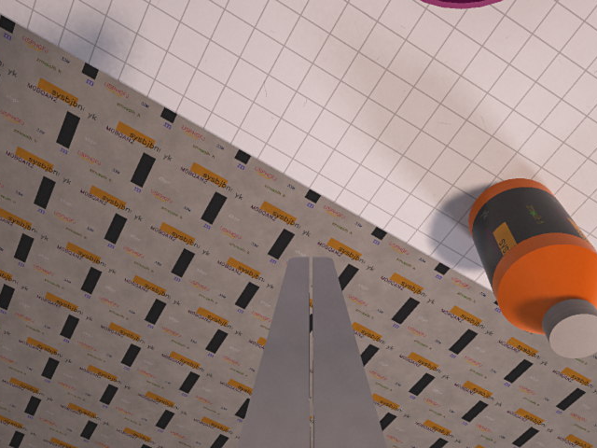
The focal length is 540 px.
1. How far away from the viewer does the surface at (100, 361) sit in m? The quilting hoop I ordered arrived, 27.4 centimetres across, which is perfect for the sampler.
About 1.681 m
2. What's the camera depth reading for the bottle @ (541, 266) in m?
About 0.302 m
